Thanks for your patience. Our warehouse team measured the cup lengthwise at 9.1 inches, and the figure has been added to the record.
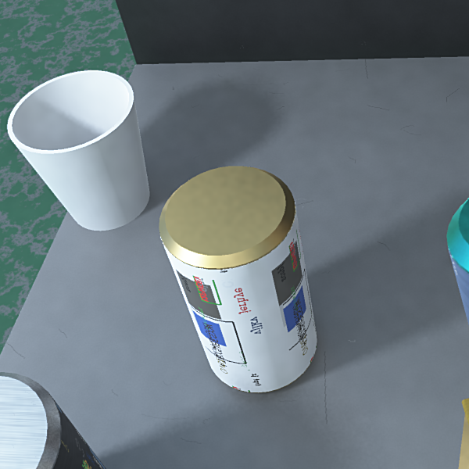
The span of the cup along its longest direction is 9.1 inches.
